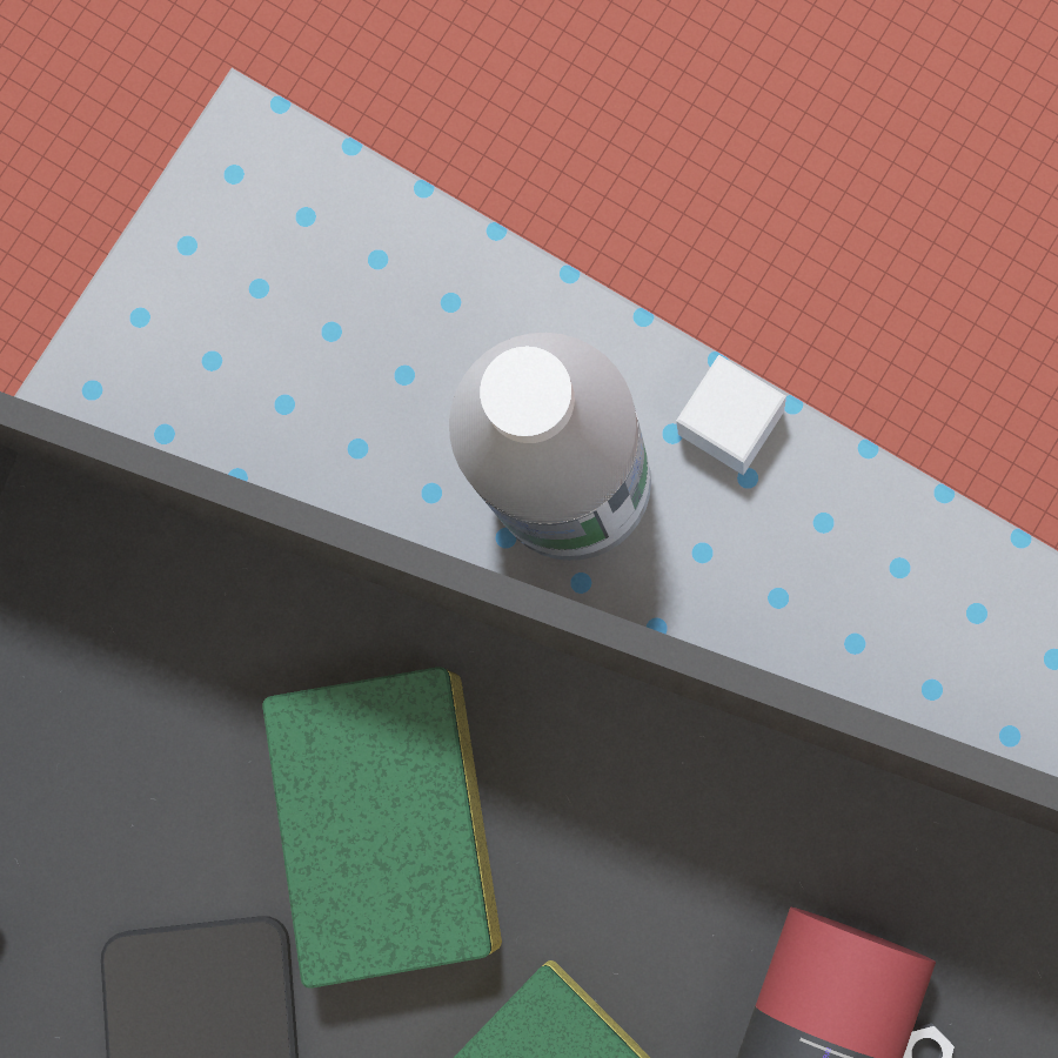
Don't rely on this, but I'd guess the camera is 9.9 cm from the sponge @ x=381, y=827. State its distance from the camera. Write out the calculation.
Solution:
Actual span ~ 11.4 cm
Endpoints: (358, 680), (403, 971)
Span in the image = sqrt((403 - 358)**2 + (971 - 680)**2) = 294 px
Focal length ~ 1910 px
Distance from the camera = focal length * actual span / span in the image = 1910 * 11.4 / 294 = 74.1 cm
